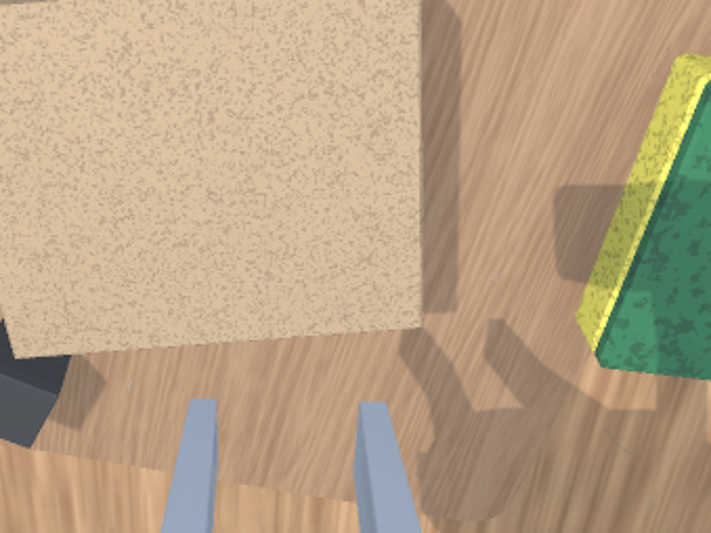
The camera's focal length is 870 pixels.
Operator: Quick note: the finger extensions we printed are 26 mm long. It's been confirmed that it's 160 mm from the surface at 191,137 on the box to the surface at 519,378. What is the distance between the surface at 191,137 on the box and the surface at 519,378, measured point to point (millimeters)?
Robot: 160 mm.
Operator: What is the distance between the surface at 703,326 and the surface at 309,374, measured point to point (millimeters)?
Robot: ~122 mm.
